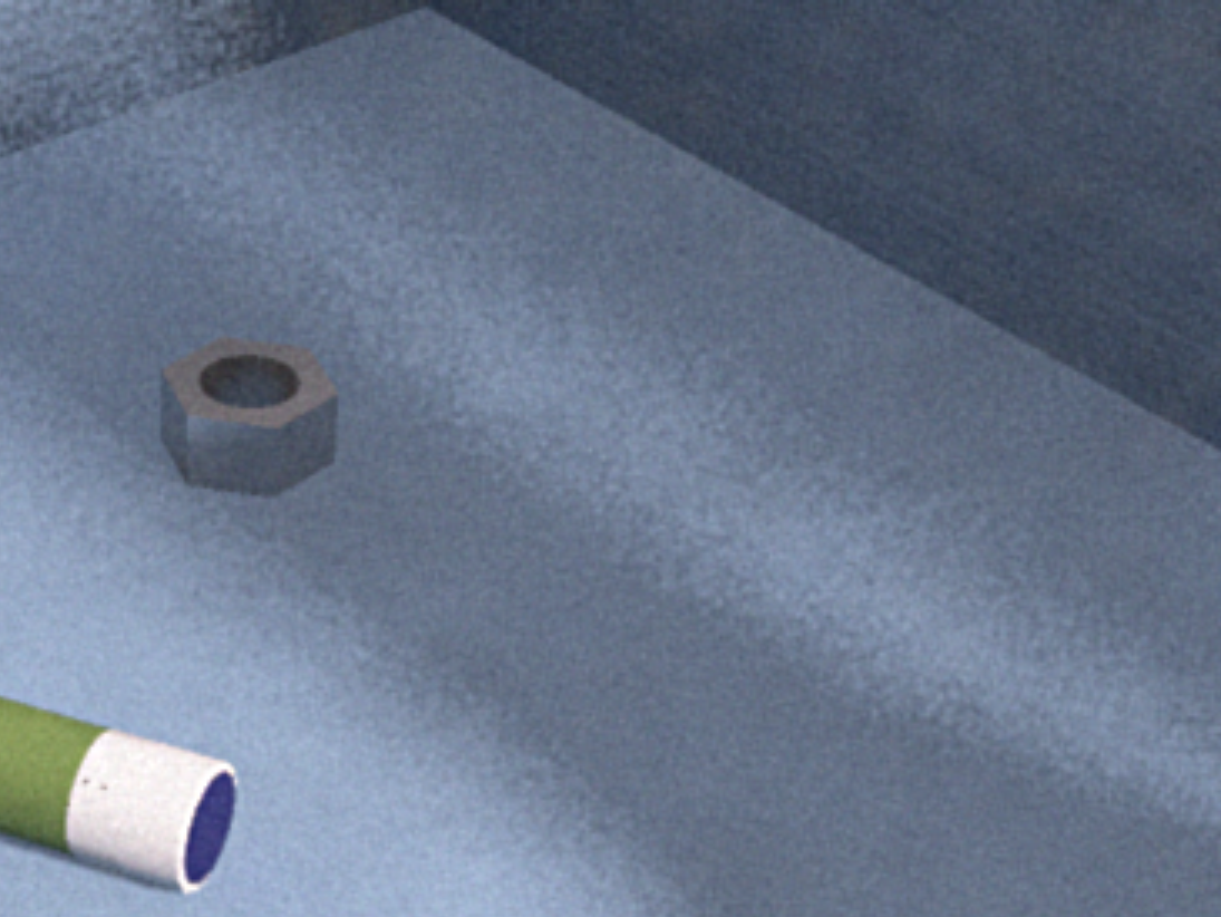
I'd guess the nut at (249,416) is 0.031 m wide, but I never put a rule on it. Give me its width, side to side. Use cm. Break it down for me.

Depth ≈ 51.3 cm
Endpoints: (162, 418), (336, 418)
Size in pixels = 336 - 162 = 174 px
Focal length ≈ 4200 px
True size = depth × size in pixels / focal length = 51.3 × 174 / 4200 = 2.1 cm
